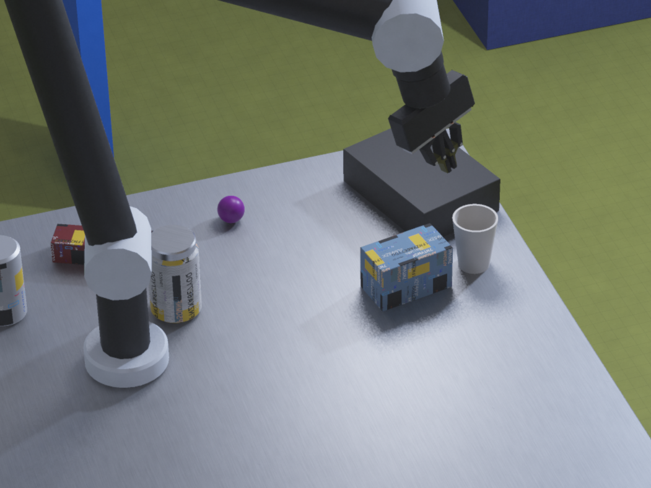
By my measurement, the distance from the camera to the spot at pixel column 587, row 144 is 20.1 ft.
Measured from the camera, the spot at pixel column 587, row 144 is 20.1 ft away.
